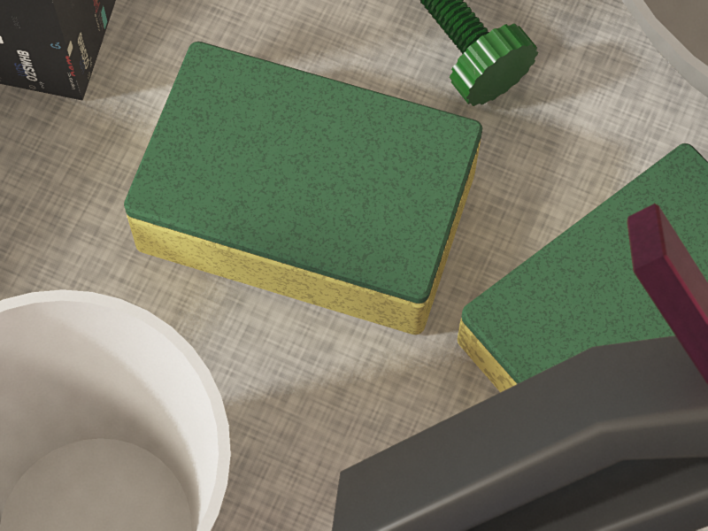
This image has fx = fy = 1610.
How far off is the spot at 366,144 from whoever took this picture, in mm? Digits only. 491
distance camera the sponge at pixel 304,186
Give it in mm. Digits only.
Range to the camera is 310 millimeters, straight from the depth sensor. 310
